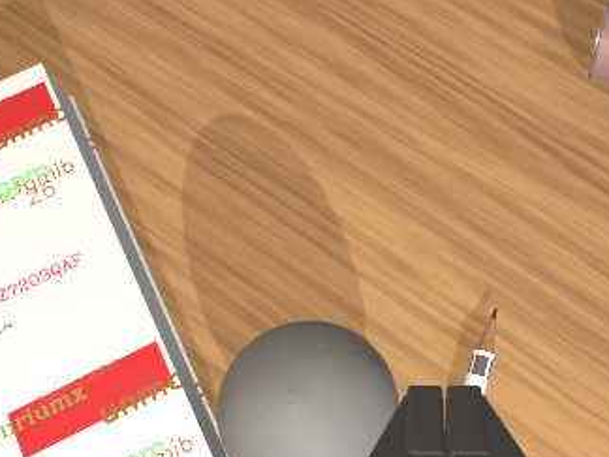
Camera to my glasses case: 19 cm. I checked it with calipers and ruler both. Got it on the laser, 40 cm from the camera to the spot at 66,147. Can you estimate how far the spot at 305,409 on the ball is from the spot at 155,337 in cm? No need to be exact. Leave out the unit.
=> 10
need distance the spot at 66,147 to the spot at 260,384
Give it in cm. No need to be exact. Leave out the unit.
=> 18
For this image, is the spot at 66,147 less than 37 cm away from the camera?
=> no
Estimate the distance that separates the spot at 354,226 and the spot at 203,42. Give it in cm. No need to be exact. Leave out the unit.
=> 14
